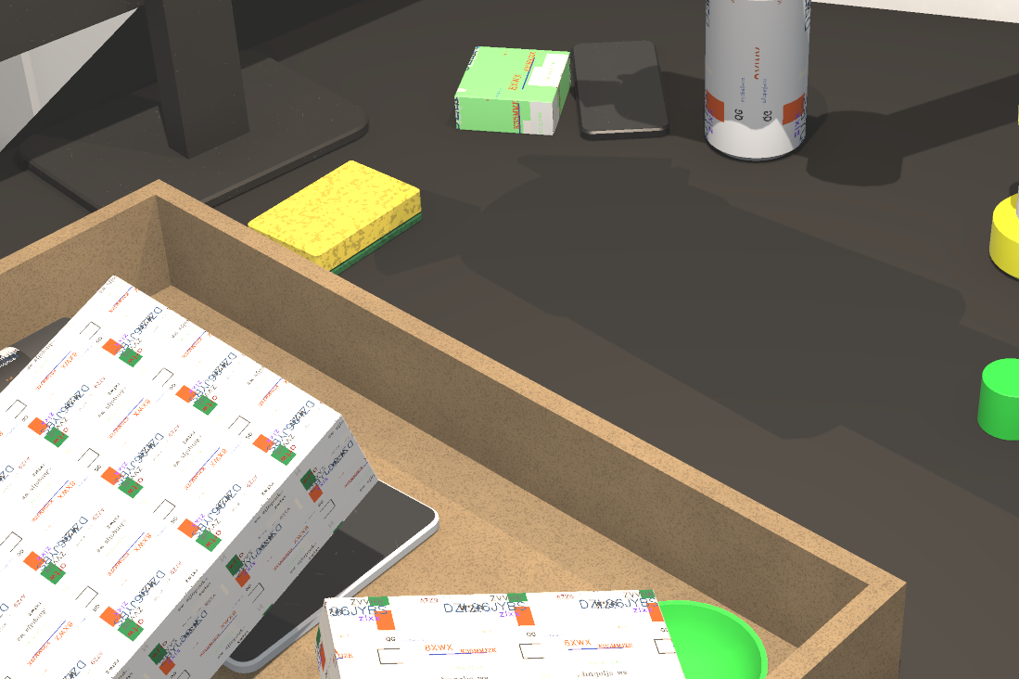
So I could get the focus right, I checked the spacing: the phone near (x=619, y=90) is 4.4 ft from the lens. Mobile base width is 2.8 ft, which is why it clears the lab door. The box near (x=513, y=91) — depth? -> 4.3 ft
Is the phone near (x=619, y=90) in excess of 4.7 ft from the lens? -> no
